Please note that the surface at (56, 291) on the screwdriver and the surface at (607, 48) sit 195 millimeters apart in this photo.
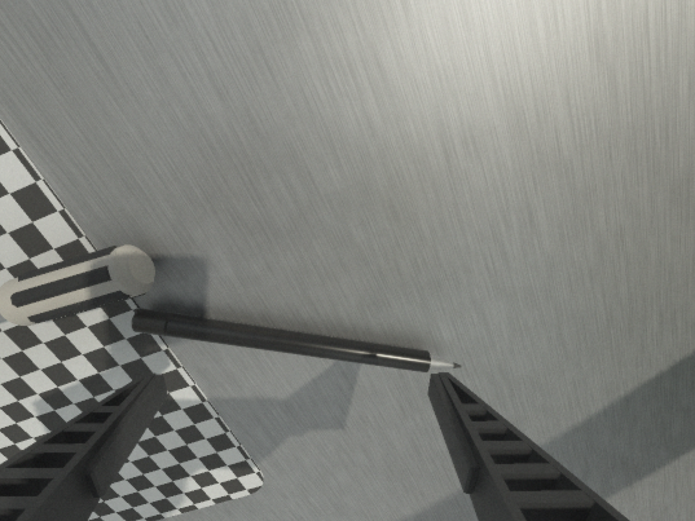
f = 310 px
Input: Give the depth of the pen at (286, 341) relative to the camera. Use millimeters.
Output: Depth: 126 millimeters.
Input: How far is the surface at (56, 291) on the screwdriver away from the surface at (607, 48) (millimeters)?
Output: Straight line: 195 millimeters.
